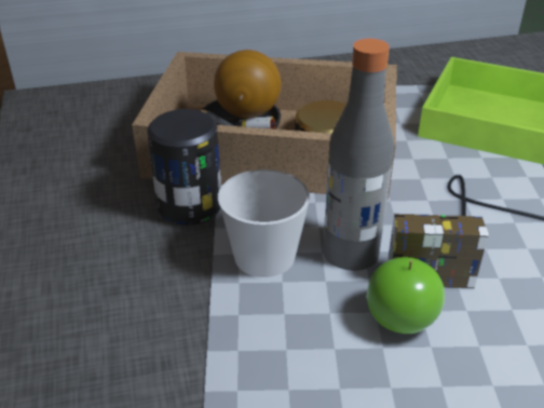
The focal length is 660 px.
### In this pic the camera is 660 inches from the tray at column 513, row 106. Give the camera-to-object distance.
That 660 inches doesn't fit this picture. I'd estimate 37.1 inches.

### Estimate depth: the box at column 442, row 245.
It's 24.6 inches away.

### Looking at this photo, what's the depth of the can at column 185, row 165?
Approximately 26.9 inches.

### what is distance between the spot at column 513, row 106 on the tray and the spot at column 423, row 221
Just about 15.8 inches.

